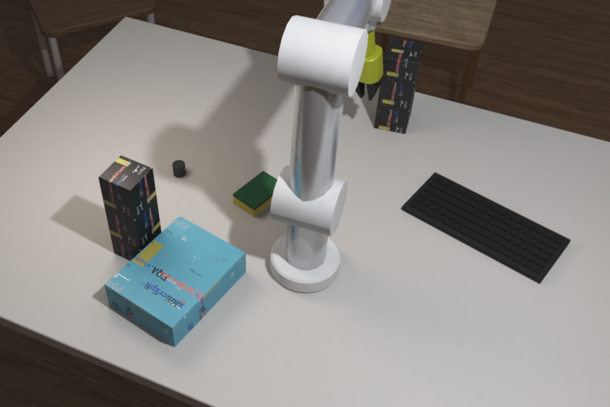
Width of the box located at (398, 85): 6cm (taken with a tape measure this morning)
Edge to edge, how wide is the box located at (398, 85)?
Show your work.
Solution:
Real size = 6.0 cm (your figure)
So the width is 6.0 cm.
